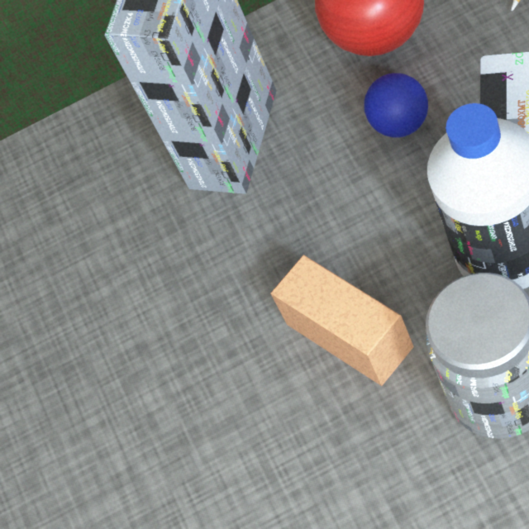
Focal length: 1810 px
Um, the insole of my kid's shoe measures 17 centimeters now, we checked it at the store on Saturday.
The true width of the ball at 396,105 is 4.2 centimeters.
